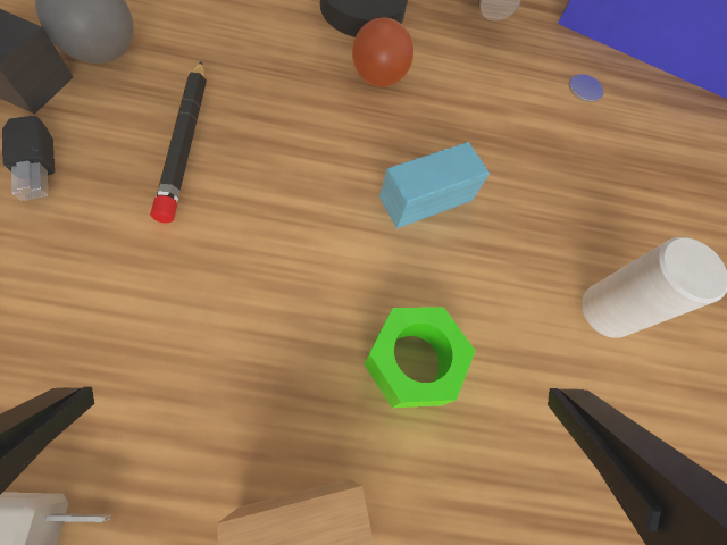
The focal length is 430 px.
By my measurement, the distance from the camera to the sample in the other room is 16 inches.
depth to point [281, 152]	9 inches
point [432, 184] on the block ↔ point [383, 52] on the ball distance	3.3 inches
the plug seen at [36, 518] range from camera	5.4 inches
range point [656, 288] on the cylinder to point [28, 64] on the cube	11.8 inches
